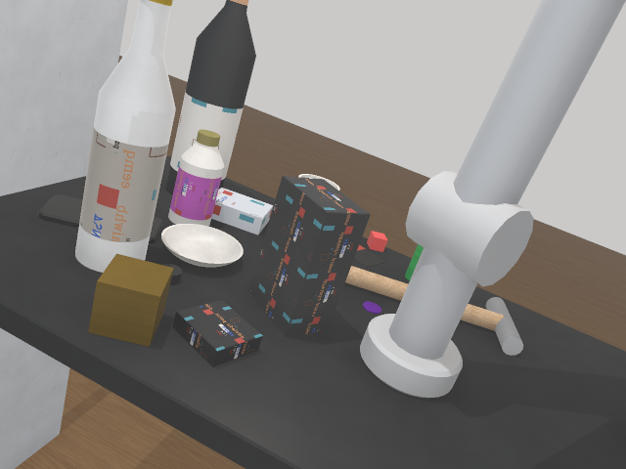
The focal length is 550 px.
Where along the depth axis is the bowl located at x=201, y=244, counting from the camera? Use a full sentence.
The depth of the bowl located at x=201, y=244 is 71.7 centimeters.
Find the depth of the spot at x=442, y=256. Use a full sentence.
The depth of the spot at x=442, y=256 is 53 centimeters.
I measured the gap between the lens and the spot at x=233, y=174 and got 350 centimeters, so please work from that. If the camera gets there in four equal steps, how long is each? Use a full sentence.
It works out to 87.5 centimeters.
